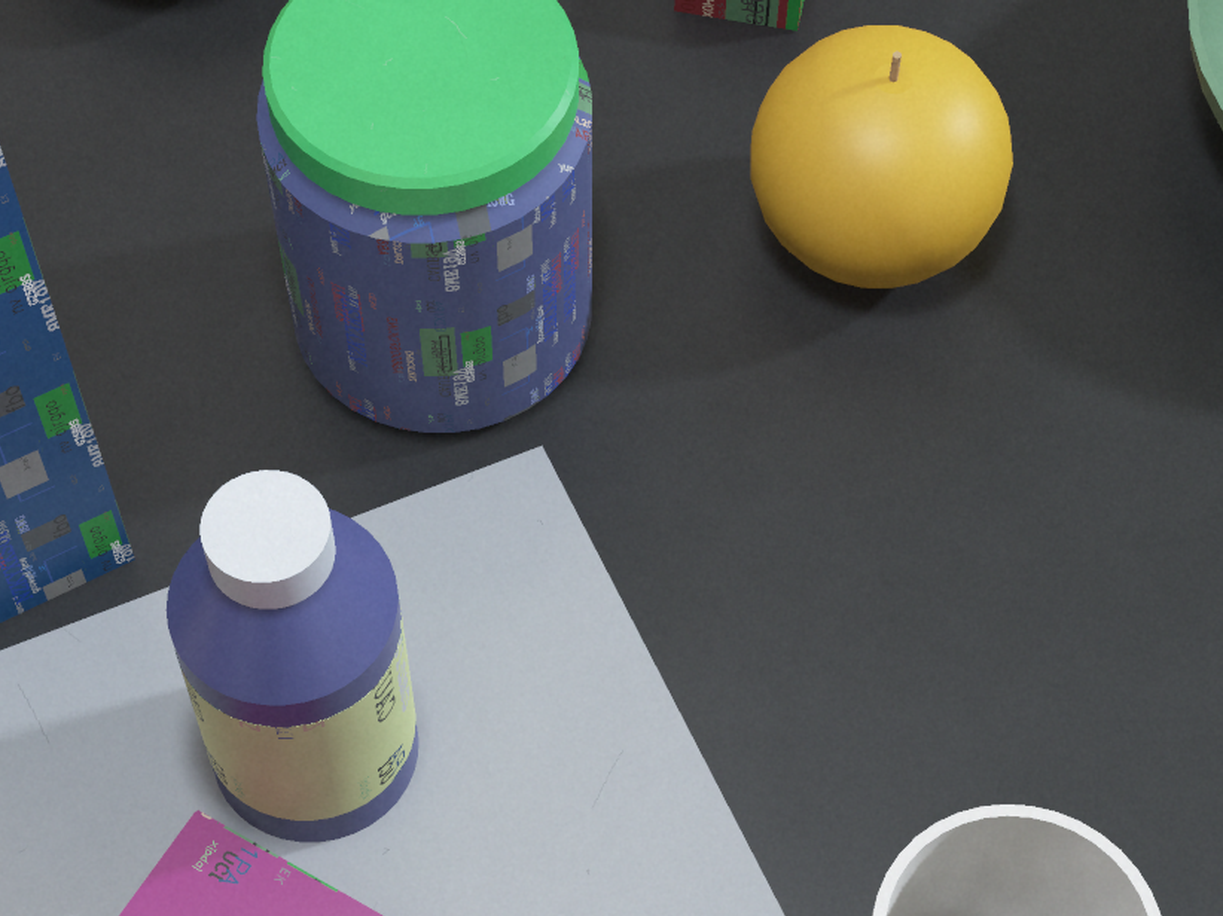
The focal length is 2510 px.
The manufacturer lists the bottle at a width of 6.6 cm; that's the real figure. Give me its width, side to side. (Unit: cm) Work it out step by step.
Actual size = 6.6 cm, as given
There's nothing to calculate: the width is 6.6 cm.
